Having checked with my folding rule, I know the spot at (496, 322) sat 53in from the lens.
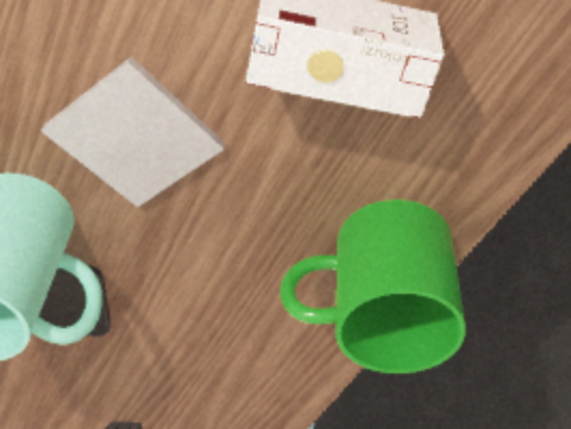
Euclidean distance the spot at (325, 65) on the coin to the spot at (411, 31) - 3in
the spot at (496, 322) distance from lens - 53in
